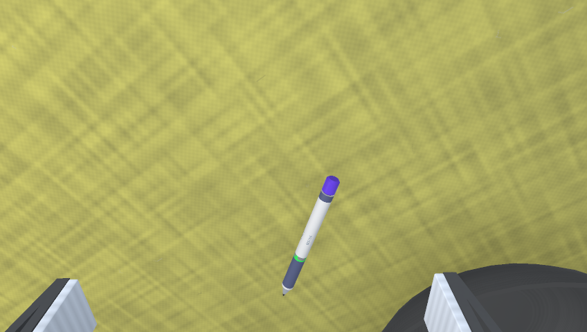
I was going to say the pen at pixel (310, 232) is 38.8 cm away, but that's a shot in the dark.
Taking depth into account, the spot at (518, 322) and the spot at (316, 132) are 19.1 cm apart.
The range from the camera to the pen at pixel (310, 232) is 20 cm.
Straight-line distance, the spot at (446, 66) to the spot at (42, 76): 18.6 cm.
